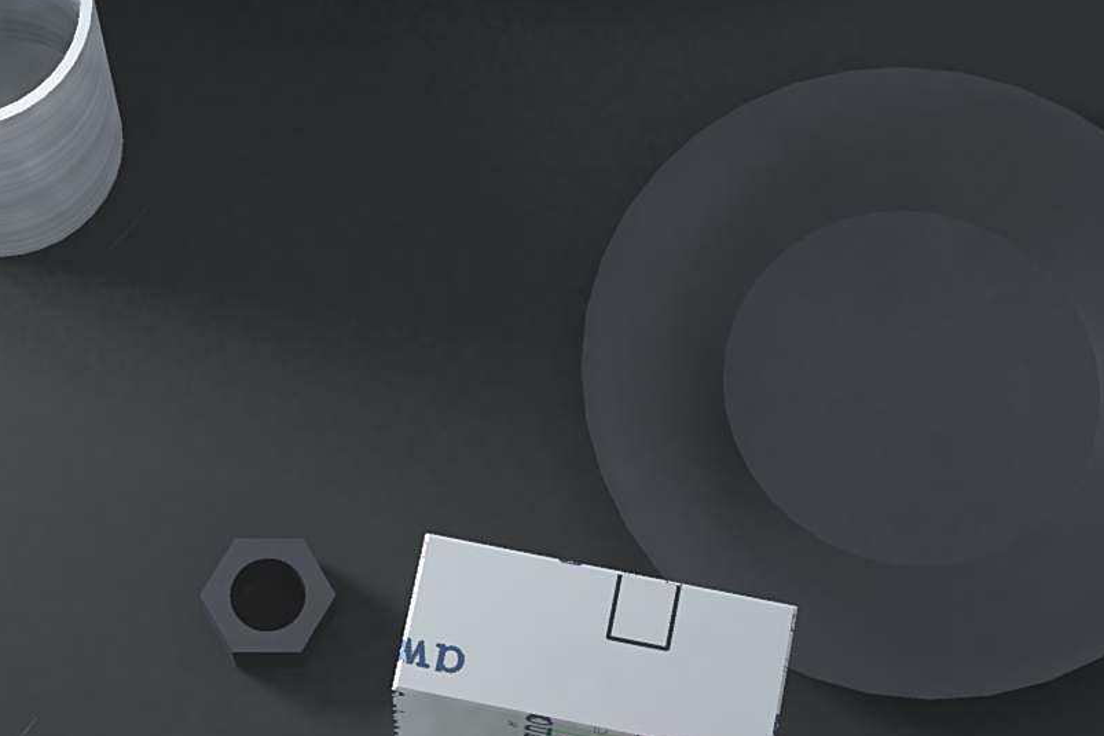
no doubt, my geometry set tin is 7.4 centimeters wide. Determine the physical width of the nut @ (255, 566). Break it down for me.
Depth ≈ 88.9 cm
Edges: (202, 603), (336, 603)
Size in the image = 336 - 202 = 134 px
Focal length ≈ 3270 px
Physical size = depth · size in the image / focal length = 88.9 · 134 / 3270 = 3.6 cm
